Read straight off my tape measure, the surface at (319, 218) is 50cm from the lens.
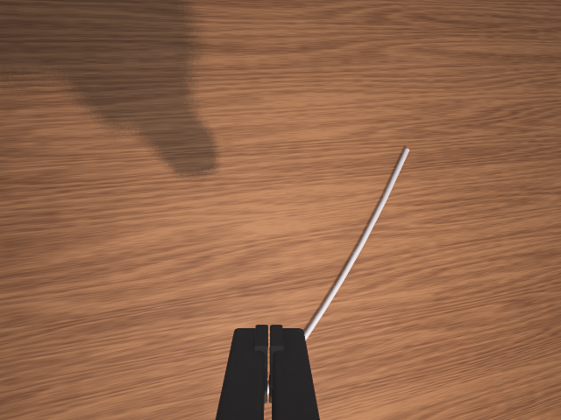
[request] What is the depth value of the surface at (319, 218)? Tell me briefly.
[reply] According to the information above, 50cm.
